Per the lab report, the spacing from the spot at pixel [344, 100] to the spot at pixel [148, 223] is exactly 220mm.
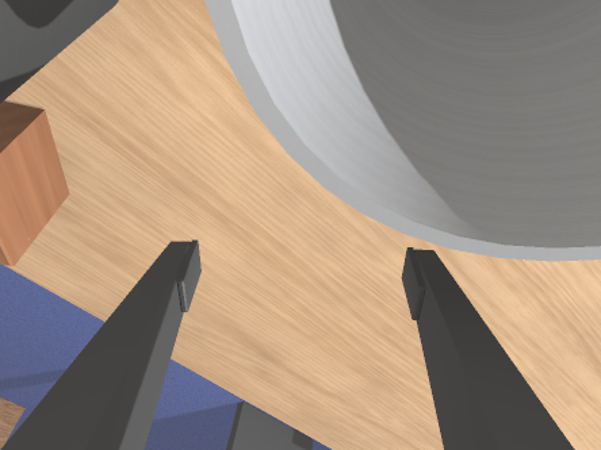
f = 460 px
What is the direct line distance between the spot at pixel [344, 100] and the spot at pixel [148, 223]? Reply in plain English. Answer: Straight-line distance, the spot at pixel [344, 100] to the spot at pixel [148, 223]: 220mm.
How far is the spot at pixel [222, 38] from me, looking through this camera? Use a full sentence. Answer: The depth at the spot at pixel [222, 38] is 74mm.
